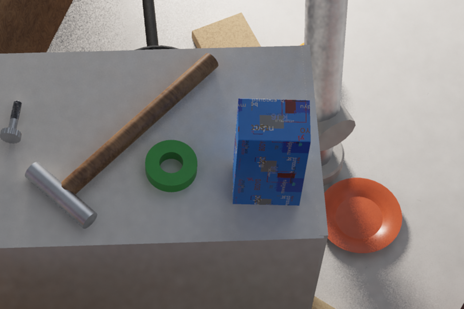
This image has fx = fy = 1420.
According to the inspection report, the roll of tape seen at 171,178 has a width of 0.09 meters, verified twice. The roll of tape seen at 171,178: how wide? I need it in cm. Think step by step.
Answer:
Real span ≈ 9.0 cm (given)
No estimate is needed, so the answer is 9.0 cm.
